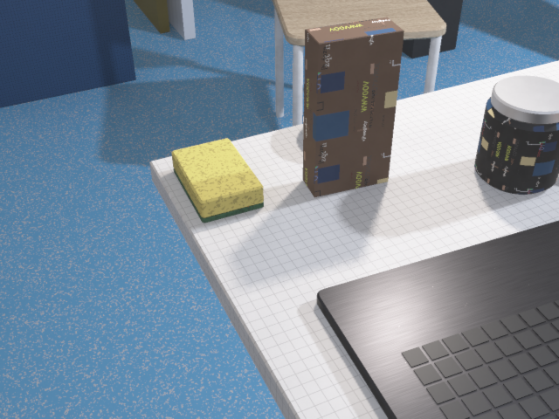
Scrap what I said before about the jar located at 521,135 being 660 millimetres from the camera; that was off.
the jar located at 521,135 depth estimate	707 millimetres
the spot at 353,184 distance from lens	759 millimetres
